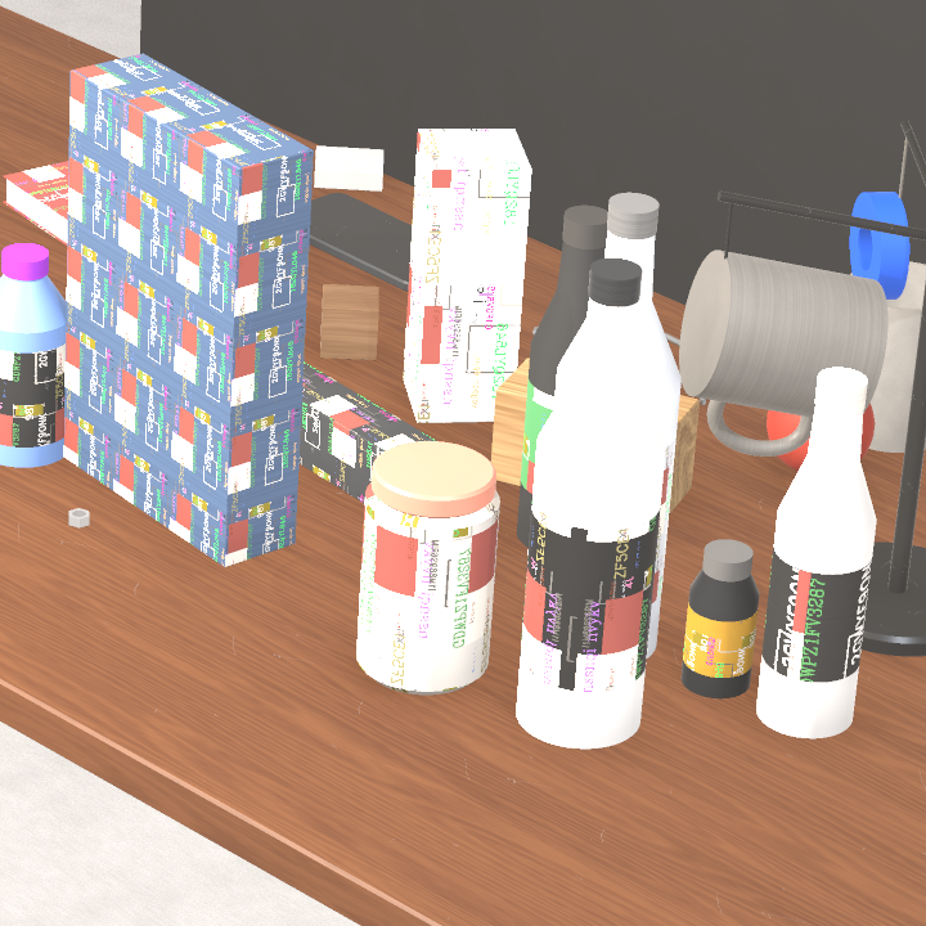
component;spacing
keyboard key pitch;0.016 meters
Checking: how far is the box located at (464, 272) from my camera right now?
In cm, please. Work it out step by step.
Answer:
Actual size ≈ 20.3 cm
Edges: (458, 422), (476, 129)
Size in pixels = √((476 − 458)² + (422 − 129)²) = 294 px
Focal length ≈ 4140 px
Distance from the camera = focal length × actual size ÷ size in pixels = 4140 × 20.3 ÷ 294 = 285.9 cm
